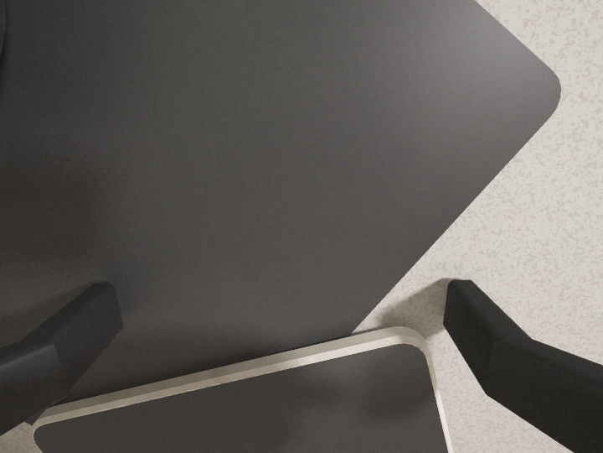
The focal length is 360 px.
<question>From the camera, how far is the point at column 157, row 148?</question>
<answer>approx. 0.105 m</answer>
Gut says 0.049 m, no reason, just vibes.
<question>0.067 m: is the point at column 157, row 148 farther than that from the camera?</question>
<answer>yep</answer>
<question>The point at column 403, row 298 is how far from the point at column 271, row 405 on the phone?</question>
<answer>approx. 0.06 m</answer>
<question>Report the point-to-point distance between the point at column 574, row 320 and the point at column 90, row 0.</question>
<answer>approx. 0.175 m</answer>
